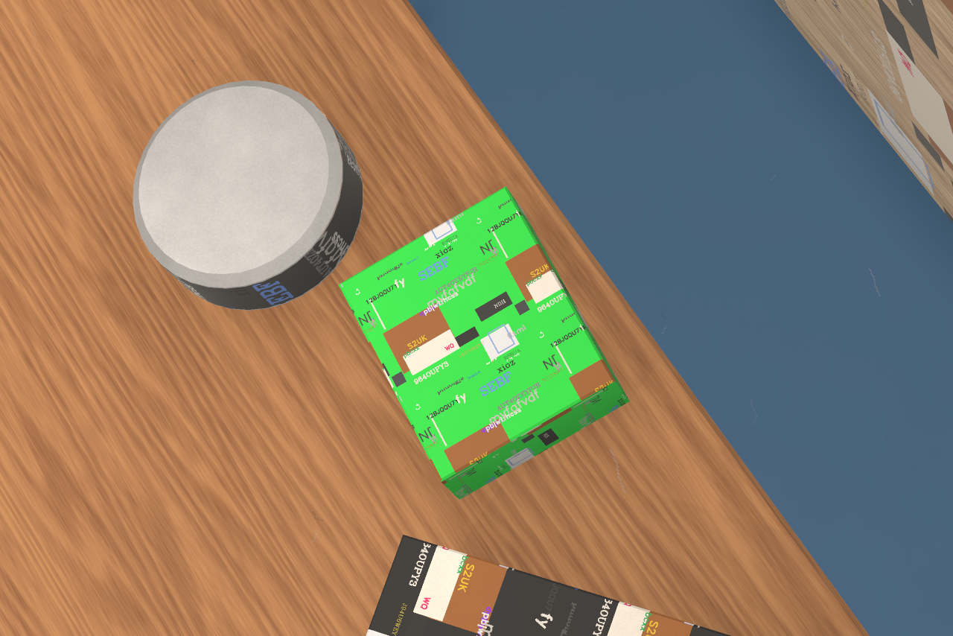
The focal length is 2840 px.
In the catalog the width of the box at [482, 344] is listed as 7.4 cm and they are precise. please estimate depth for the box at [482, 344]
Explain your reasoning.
Real span = 7.4 cm (your figure)
Endpoints: (395, 392), (569, 294)
Span in pixels = sqrt((569 - 395)^2 + (392 - 294)^2) = 200 px
Distance from the camera = focal length * real span / span in pixels = 2840 * 7.4 / 200 = 105.1 cm
